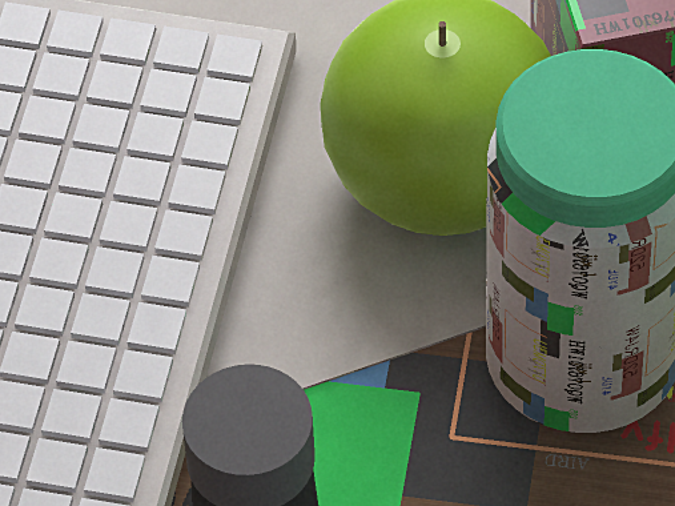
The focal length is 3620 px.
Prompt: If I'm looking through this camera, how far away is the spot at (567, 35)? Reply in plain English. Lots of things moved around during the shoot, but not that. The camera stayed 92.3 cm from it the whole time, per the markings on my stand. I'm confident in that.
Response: The distance from the camera to the spot at (567, 35) is 92.3 cm.

